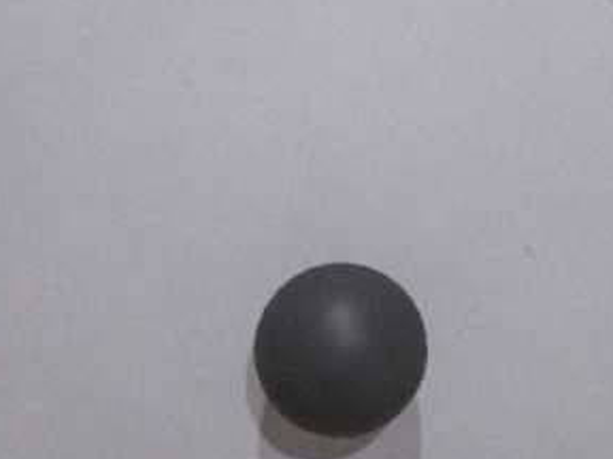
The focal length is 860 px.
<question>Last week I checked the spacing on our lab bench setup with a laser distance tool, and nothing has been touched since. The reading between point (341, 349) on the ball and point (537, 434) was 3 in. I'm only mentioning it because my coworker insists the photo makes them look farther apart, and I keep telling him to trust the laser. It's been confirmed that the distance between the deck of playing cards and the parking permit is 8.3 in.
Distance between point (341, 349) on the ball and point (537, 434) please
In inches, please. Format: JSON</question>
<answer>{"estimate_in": 3}</answer>
